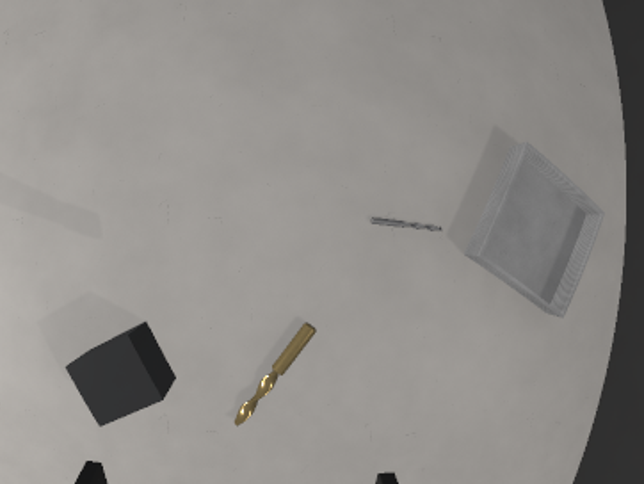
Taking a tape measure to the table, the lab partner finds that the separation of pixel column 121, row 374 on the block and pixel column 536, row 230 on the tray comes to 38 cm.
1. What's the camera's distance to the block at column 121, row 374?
25.6 cm
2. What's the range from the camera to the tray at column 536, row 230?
35.4 cm
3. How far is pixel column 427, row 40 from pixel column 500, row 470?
43.5 cm
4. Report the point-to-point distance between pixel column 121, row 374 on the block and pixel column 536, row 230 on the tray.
38 cm
